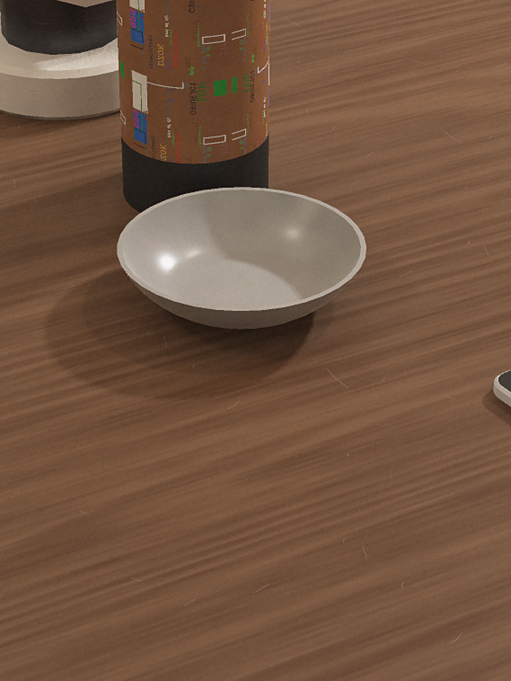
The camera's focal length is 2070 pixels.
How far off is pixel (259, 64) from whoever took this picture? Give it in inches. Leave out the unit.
46.7
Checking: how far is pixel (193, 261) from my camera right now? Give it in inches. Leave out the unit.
46
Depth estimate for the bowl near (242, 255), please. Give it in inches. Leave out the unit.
46.3
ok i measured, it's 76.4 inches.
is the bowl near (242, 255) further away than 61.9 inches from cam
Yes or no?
yes
